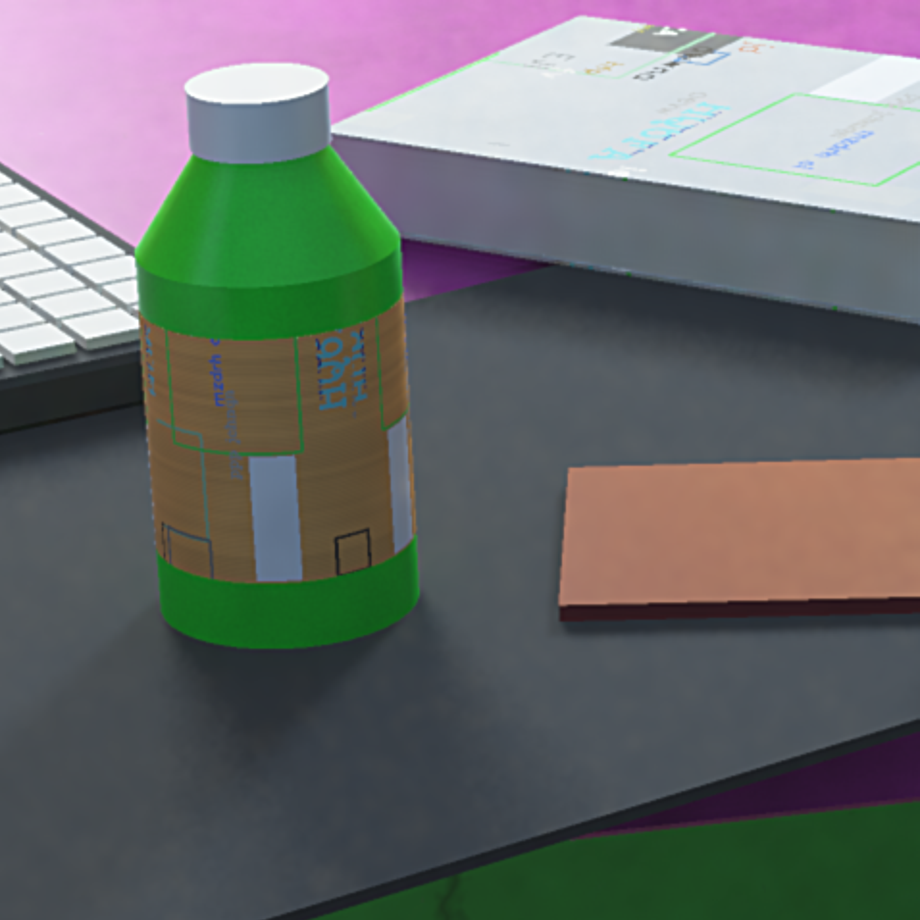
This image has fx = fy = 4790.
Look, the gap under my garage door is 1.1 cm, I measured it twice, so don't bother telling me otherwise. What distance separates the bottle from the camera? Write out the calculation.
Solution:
Real size ≈ 12.3 cm
Endpoints: (255, 63), (292, 647)
Size in pixels = √((292 - 255)² + (647 - 63)²) = 585 px
Distance = focal length · real size / size in pixels = 4790 · 12.3 / 585 = 100.7 cm
